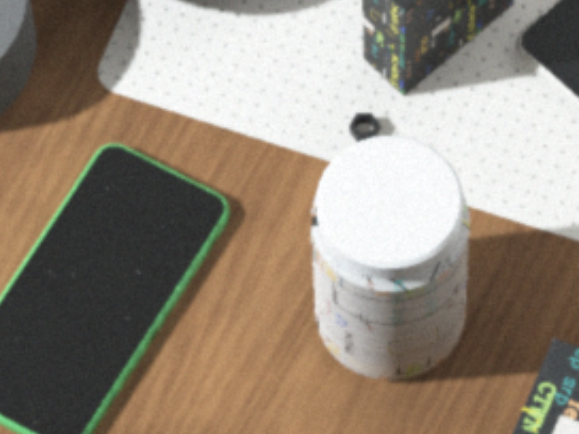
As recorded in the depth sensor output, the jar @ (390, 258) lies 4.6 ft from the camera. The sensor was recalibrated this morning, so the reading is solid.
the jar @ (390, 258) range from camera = 4.6 ft
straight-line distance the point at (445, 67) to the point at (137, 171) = 0.5 ft
